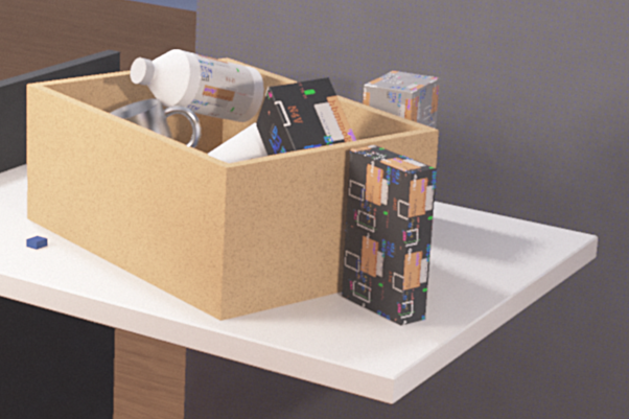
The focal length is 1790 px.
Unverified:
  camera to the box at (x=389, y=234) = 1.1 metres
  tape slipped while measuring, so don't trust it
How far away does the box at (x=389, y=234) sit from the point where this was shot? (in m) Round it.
1.9 metres.

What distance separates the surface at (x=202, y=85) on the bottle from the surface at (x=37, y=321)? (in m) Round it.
0.5 metres.

